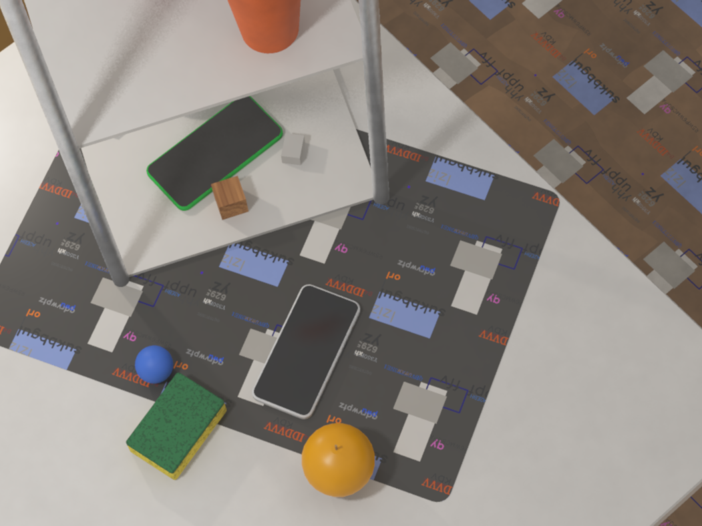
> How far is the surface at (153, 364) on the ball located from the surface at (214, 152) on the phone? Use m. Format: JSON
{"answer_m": 0.27}
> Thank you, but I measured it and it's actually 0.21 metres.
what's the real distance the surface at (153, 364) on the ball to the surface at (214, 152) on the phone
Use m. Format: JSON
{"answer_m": 0.21}
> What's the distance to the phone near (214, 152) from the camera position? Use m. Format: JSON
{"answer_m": 1.51}
